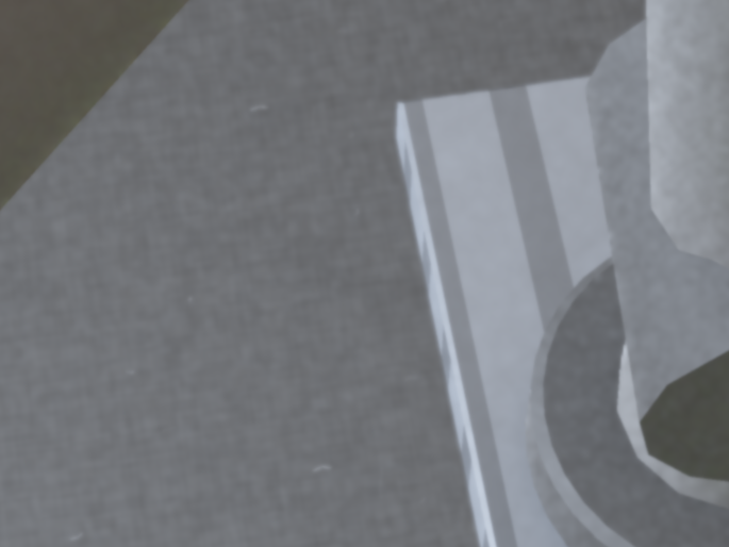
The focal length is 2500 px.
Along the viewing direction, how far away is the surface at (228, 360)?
68 inches

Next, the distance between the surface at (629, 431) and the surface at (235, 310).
37 inches

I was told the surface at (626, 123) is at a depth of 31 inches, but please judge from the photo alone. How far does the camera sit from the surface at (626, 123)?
29 inches

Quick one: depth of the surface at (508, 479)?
34 inches

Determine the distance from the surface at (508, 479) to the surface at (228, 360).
35 inches

